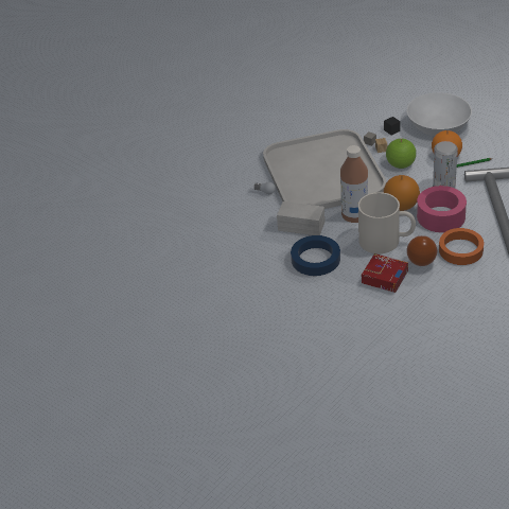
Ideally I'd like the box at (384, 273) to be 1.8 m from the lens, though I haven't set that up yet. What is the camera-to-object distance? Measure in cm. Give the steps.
Real size ≈ 8.4 cm
Opposite edges: (366, 268), (403, 278)
Size in the image = √((403 − 366)² + (278 − 268)²) = 38 px
Focal length ≈ 1090 px
Distance = focal length × real size ÷ size in the image = 1090 × 8.4 ÷ 38 = 240.9 cm
